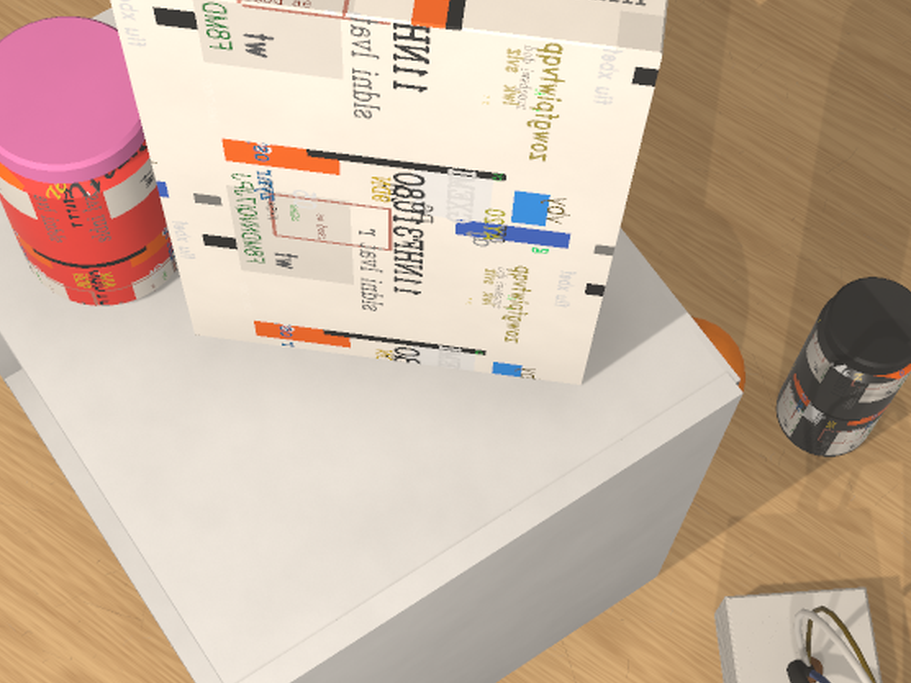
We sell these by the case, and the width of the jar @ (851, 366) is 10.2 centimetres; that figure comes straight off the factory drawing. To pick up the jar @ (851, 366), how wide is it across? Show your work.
True size ≈ 10.2 cm, as given
So the width is 10.2 cm.
